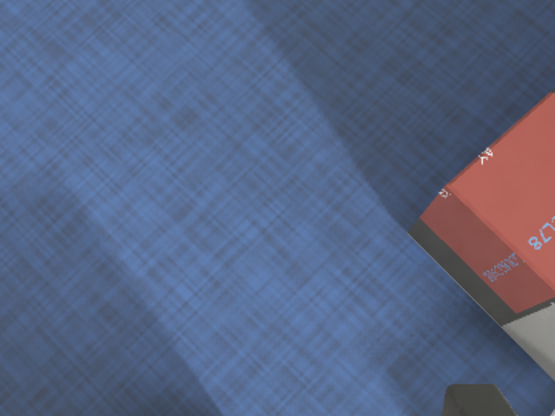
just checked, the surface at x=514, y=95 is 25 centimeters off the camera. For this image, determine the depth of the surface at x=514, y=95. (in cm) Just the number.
25

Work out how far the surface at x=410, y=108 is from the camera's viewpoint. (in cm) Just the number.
24.7

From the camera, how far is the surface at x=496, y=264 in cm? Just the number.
19.7

